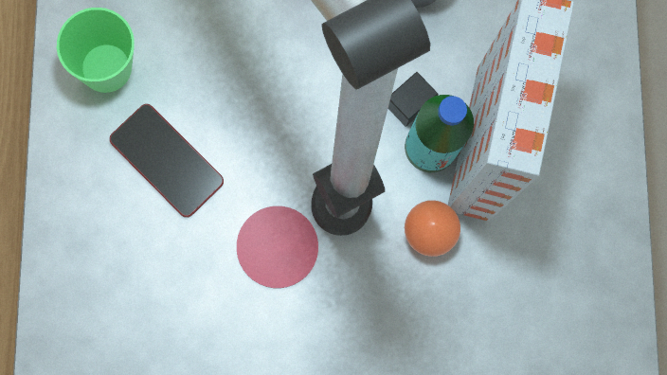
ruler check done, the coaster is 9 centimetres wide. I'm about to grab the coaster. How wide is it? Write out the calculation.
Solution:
Physical size = 9.0 cm (as stated)
Answer: 9.0 cm
